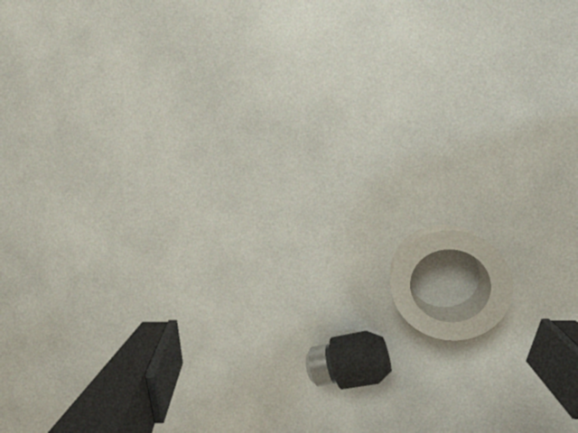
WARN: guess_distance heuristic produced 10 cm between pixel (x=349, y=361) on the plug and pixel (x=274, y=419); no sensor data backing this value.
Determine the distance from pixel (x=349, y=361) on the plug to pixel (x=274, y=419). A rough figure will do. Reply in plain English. Somewhere around 7 cm.
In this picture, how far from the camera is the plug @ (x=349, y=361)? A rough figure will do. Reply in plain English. About 16 cm from the camera.
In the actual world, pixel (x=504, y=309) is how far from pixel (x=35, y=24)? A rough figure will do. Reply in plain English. About 29 cm apart.
